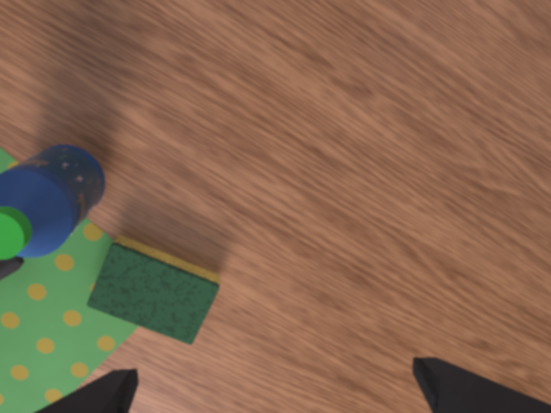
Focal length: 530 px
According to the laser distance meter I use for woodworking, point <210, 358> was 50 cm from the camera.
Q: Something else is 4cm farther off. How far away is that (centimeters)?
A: 54cm.
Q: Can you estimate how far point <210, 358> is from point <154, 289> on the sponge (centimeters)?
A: ~10cm.
